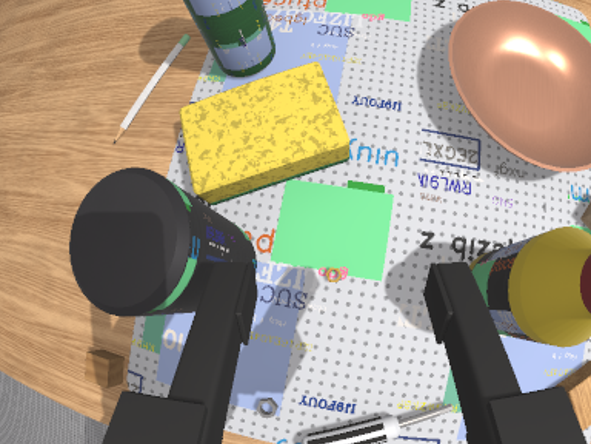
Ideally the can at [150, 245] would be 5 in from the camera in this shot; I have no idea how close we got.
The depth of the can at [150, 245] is 5.5 in.
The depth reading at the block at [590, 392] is 7.2 in.
